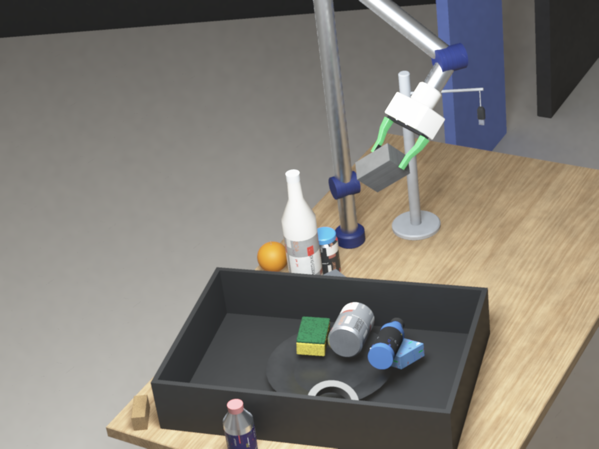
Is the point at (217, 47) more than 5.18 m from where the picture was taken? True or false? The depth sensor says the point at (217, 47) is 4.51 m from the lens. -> false
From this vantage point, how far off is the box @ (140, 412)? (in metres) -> 2.18
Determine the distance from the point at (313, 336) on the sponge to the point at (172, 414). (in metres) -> 0.26
